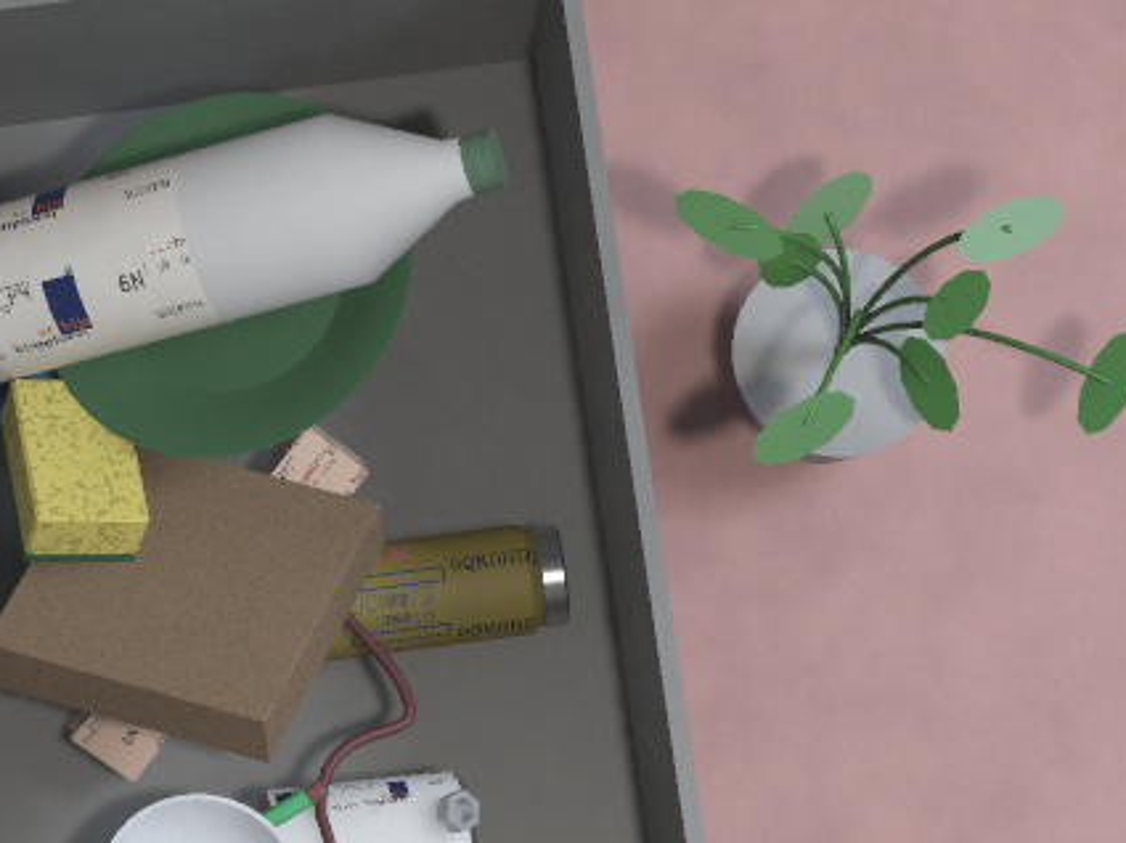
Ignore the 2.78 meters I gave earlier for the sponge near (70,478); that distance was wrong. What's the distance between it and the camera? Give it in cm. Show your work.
True size ~ 9.8 cm
Endpoints: (56, 380), (89, 560)
Size in the image = sqrt((89 - 56)**2 + (560 - 380)**2) = 183 px
Focal length ~ 4630 px
Distance from the camera = focal length * true size / size in the image = 4630 * 9.8 / 183 = 247.9 cm
